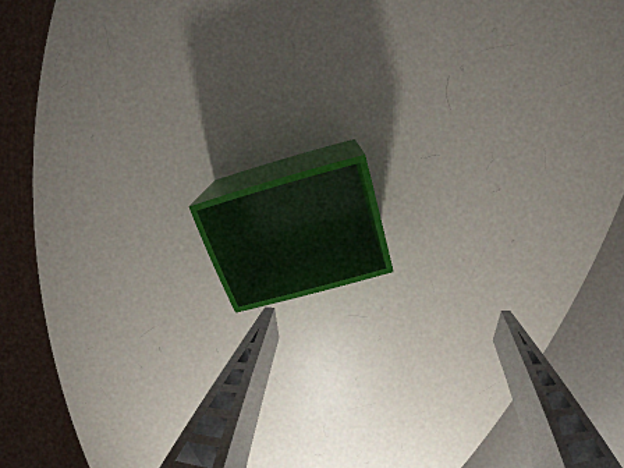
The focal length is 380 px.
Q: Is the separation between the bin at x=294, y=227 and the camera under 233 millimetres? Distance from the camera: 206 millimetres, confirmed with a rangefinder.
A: Yes
